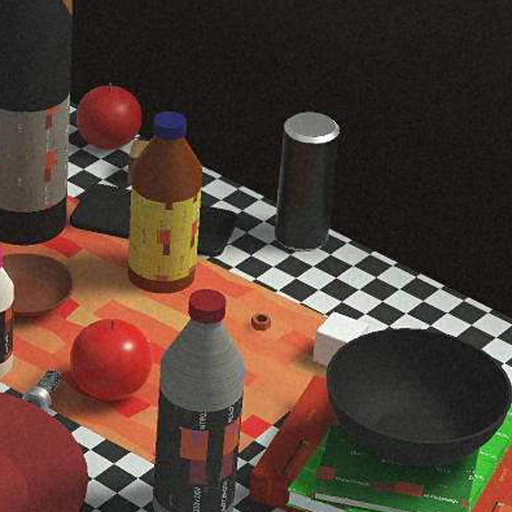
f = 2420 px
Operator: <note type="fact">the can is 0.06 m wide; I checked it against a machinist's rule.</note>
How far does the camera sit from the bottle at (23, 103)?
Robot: 2.64 m
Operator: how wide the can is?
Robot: 0.06 m
